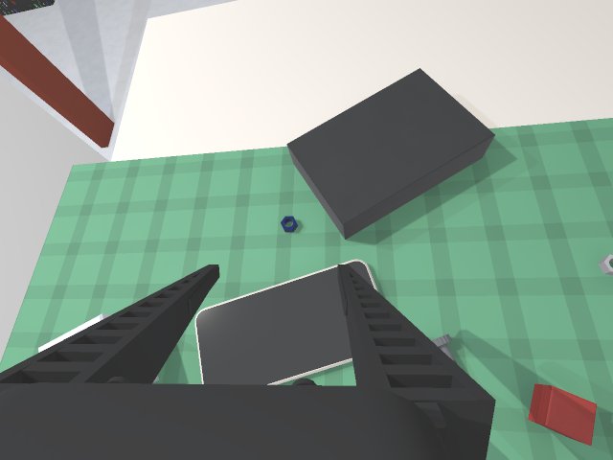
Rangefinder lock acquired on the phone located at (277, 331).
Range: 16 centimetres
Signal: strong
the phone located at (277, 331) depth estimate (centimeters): 16
